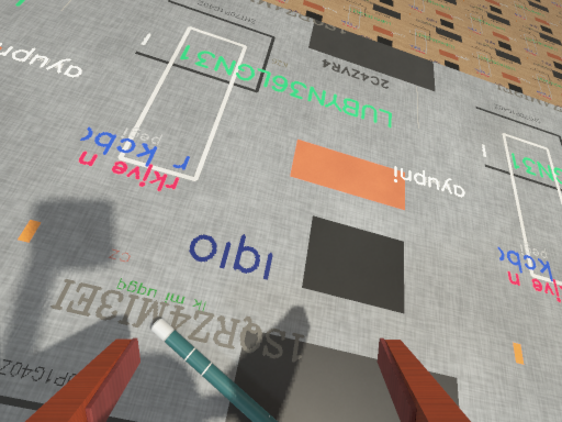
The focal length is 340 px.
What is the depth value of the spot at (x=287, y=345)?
20.6 cm

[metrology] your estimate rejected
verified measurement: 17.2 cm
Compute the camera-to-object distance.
17.2 cm

